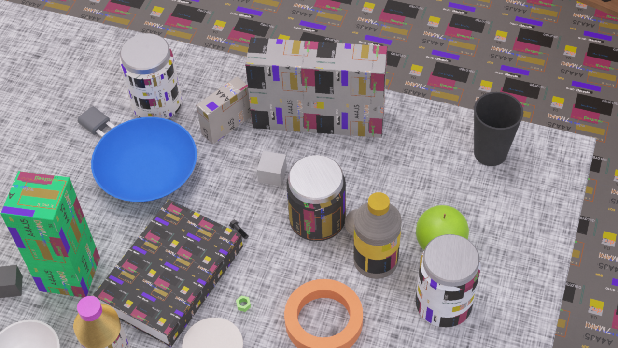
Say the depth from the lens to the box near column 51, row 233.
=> ~1.33 meters
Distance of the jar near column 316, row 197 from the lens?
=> ~1.42 meters
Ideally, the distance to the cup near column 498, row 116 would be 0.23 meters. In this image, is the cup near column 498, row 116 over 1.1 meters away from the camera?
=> yes
